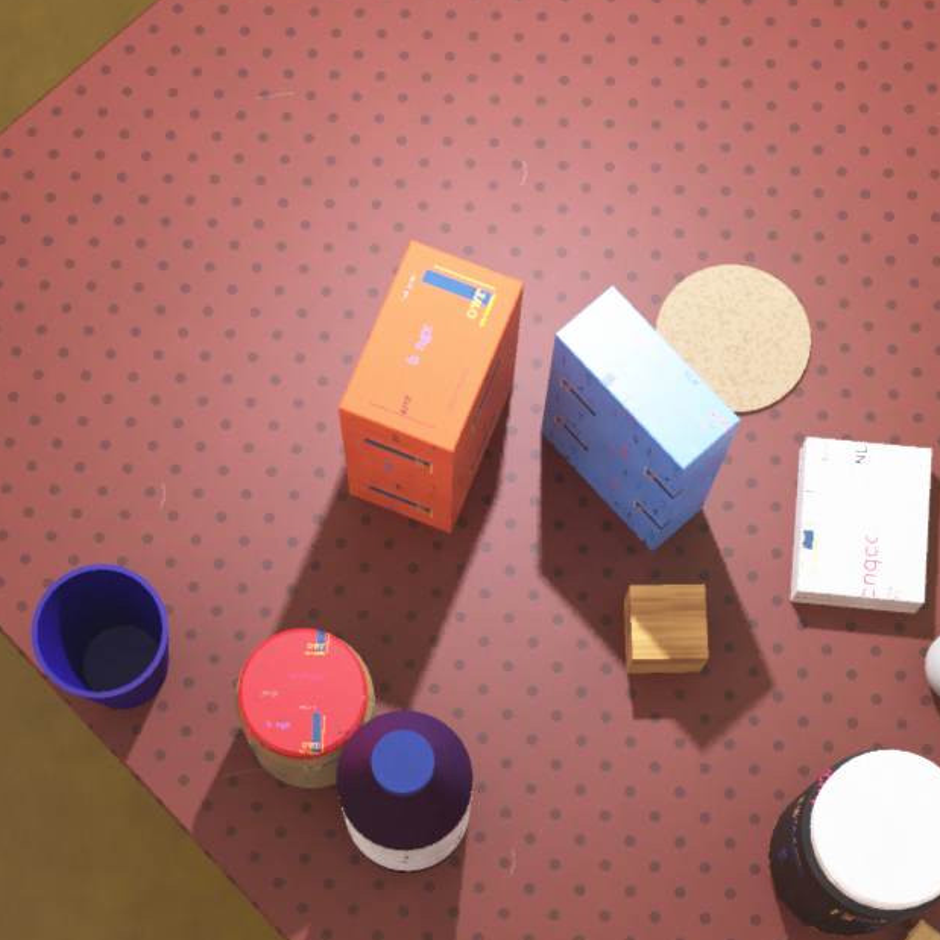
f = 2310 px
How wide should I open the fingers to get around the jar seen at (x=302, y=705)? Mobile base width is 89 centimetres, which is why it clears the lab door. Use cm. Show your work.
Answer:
Distance from the camera ≈ 118.1 cm
Edges: (244, 669), (350, 734)
Size in pixels = sqrt((350 - 244)^2 + (734 - 669)^2) = 124 px
Real size = distance from the camera * size in pixels / focal length = 118.1 * 124 / 2310 = 6.3 cm
